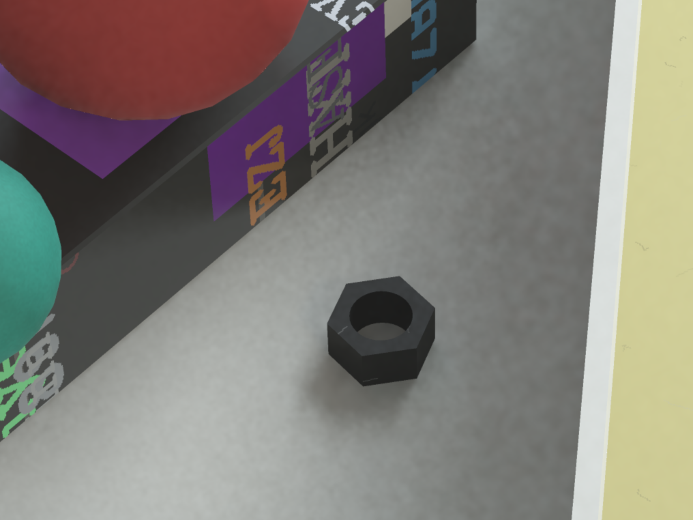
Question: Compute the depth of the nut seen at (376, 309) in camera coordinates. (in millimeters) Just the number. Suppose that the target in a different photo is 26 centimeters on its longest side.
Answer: 635

